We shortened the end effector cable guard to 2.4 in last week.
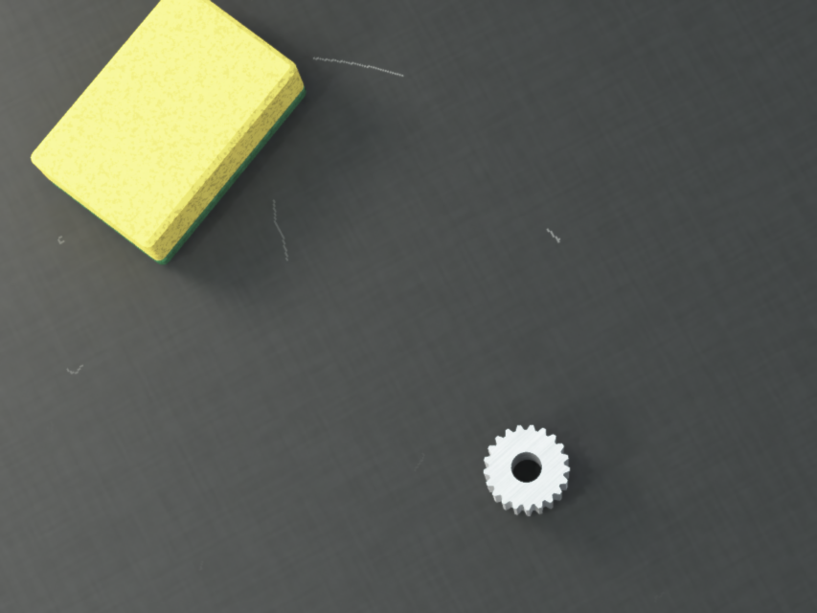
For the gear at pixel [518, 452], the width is 1.2 in.
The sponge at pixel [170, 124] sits 25.9 in from the camera.
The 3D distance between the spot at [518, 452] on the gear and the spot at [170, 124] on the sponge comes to 6.9 in.
